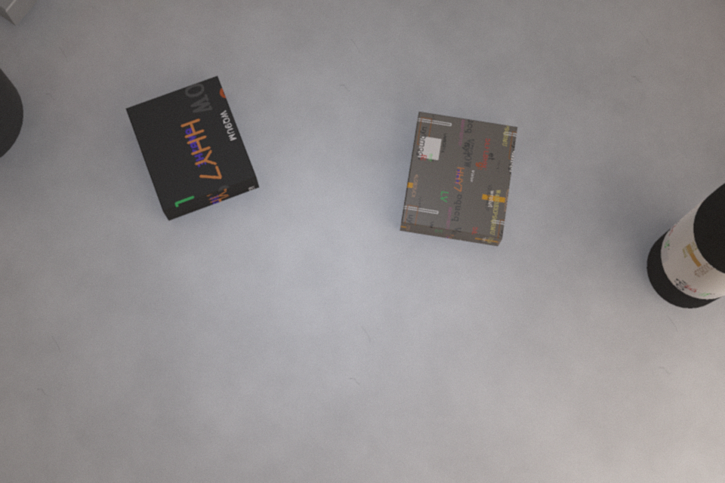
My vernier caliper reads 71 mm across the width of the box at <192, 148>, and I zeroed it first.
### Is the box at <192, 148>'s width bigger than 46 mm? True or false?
true

